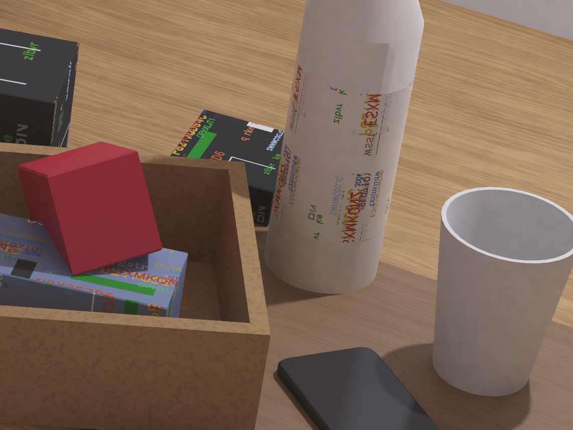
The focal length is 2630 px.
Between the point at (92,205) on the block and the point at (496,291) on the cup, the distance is 0.25 metres.
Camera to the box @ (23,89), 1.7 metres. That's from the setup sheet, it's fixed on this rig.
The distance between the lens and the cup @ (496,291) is 1.58 metres.
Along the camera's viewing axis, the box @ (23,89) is 1.7 metres out.
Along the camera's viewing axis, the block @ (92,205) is 1.55 metres out.
